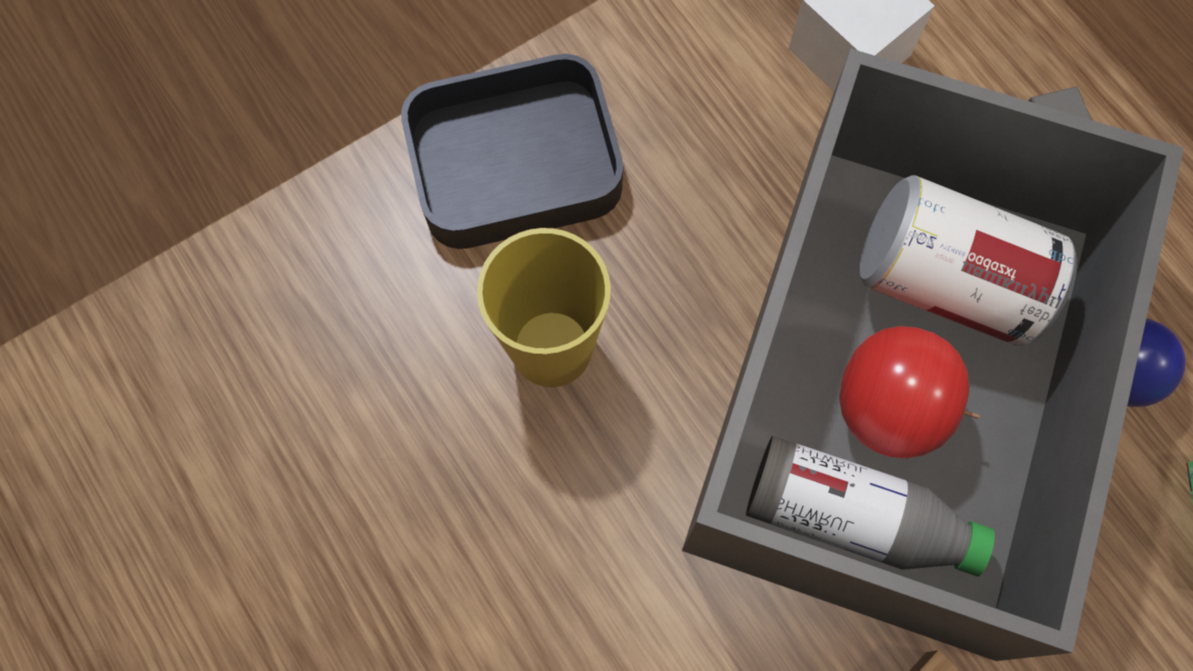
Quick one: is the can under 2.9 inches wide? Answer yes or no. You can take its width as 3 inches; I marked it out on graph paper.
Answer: no
